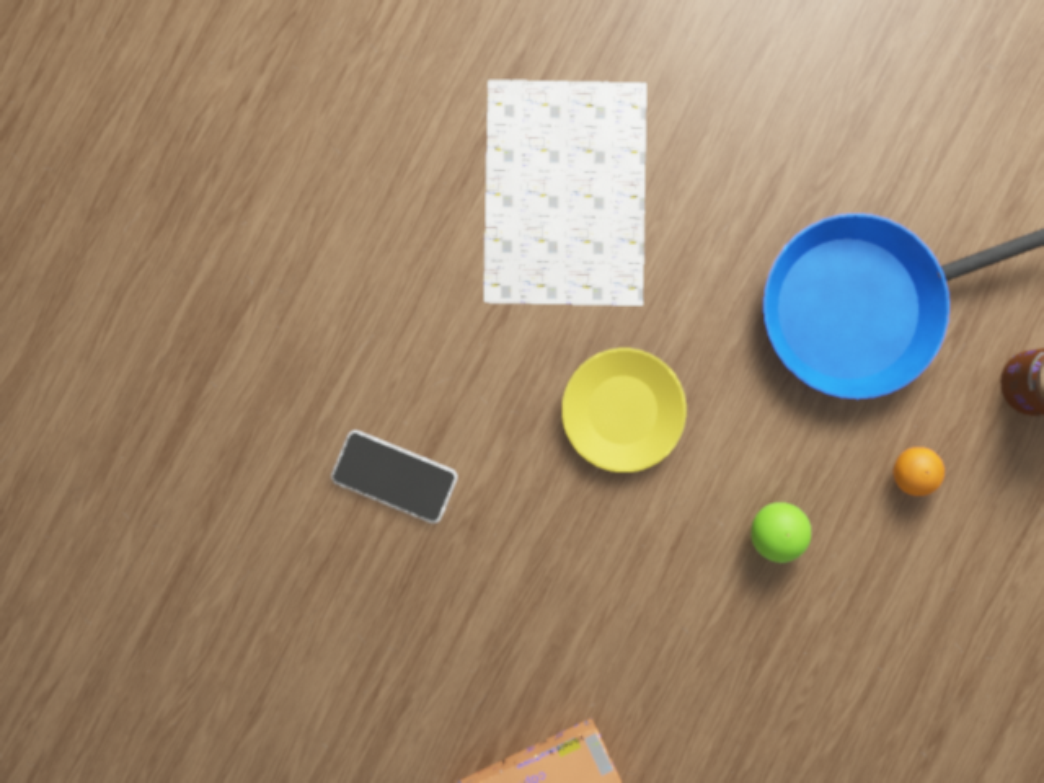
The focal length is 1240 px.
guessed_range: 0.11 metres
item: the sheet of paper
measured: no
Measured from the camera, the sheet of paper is 1.65 metres away.
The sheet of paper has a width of 0.21 metres.
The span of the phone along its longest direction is 0.15 metres.
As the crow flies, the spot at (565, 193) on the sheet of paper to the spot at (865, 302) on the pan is 0.42 metres.
